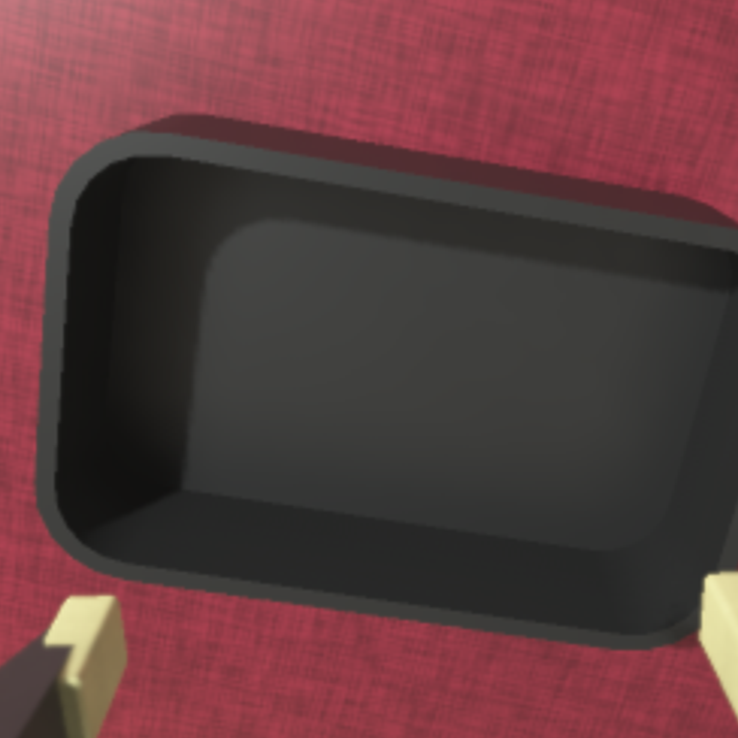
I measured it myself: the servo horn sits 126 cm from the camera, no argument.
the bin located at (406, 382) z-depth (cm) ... 39
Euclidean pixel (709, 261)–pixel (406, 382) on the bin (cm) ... 13
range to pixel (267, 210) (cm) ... 37
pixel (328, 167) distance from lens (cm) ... 30
